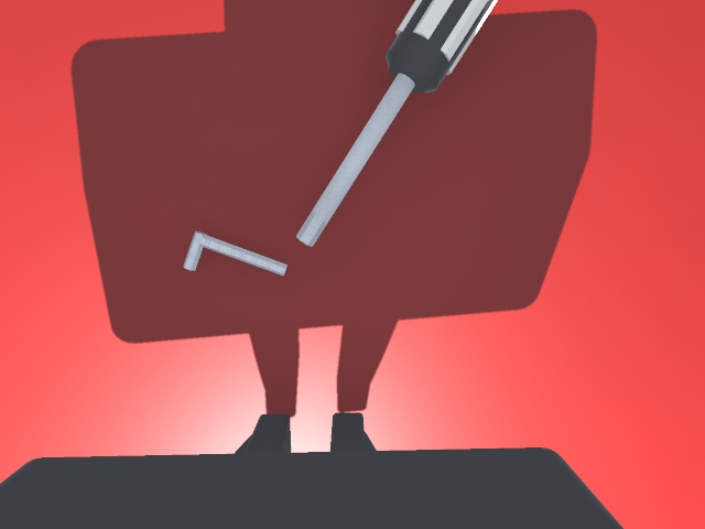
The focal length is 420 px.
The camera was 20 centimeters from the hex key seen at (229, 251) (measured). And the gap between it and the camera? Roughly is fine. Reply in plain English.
That's 20 centimeters.
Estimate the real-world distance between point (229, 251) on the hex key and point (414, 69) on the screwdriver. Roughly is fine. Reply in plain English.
I get 12 centimeters.
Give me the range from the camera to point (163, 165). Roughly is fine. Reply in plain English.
20 centimeters from the camera.
